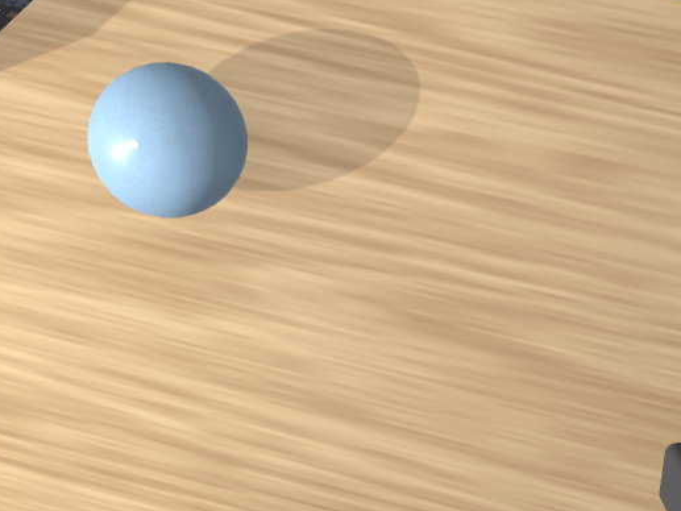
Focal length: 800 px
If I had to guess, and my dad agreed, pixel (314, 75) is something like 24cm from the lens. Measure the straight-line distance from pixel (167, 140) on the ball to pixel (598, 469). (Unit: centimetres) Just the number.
15.8
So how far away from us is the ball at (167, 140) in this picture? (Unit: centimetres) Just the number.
20.7
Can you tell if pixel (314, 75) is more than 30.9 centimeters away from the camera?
no
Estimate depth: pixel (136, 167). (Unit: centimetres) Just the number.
20.9
